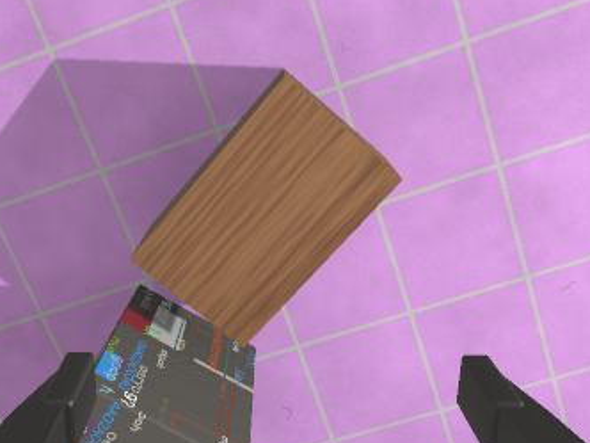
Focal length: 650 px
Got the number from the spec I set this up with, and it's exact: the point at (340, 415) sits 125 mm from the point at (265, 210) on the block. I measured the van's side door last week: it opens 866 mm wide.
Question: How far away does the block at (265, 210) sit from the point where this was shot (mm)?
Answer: 235 mm.

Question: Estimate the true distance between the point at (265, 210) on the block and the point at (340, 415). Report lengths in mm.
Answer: 125 mm.

